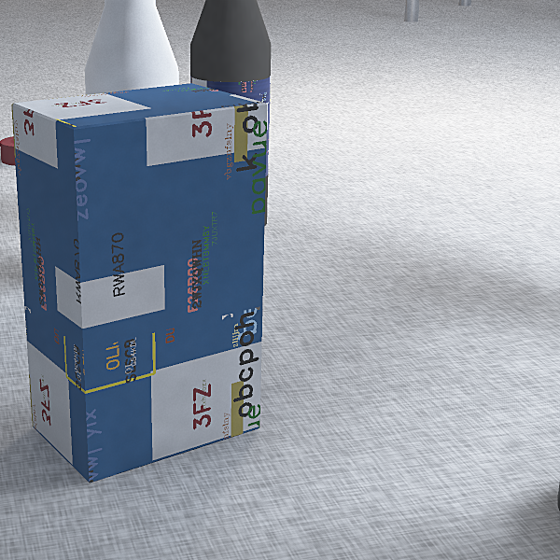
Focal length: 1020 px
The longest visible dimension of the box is 6.6 inches.
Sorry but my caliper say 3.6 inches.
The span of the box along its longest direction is 3.6 inches.
